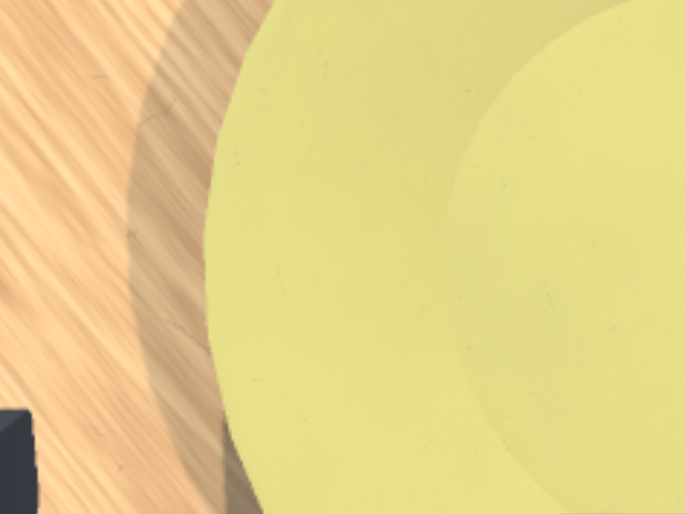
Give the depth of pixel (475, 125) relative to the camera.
31.8 centimetres

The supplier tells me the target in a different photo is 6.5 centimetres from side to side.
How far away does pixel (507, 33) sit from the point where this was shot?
32.1 centimetres

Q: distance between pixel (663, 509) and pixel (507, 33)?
10.3 centimetres

